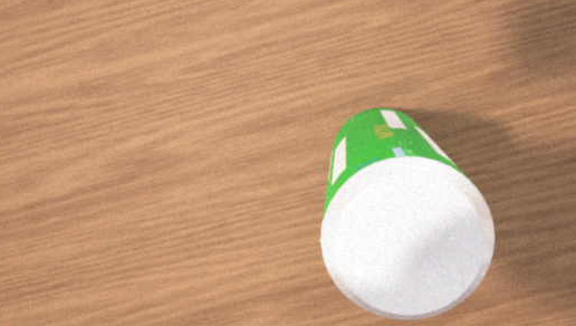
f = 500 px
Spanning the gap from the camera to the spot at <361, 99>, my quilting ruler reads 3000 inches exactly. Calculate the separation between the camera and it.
That 3000 inches doesn't fit this picture. I'd estimate 10.7 inches.

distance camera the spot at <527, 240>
Approximately 11 inches

